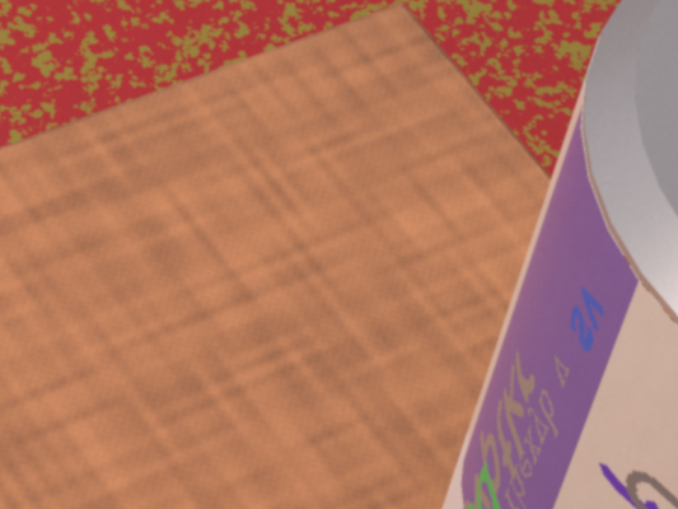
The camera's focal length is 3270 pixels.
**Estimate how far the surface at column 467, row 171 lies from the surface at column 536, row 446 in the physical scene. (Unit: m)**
I get 0.127m.

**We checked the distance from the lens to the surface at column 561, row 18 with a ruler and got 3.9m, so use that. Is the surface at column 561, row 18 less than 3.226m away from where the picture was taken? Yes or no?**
no

